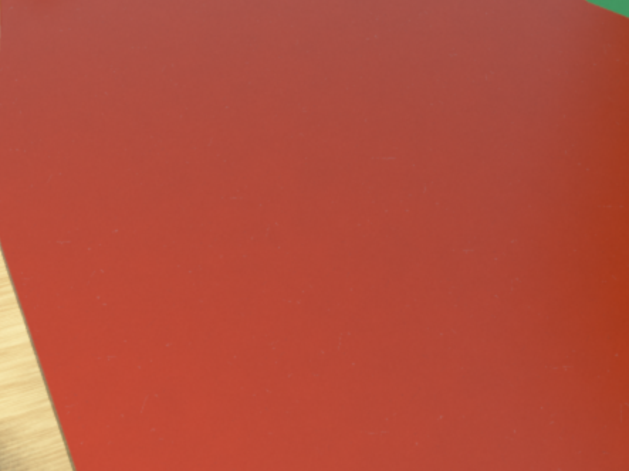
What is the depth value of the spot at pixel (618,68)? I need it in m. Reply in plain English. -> The range from the camera to the spot at pixel (618,68) is 2.47 meters.
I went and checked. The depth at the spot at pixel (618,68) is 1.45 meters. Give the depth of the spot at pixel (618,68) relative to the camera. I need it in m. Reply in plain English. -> Along the camera's viewing axis, the spot at pixel (618,68) is 1.45 meters out.
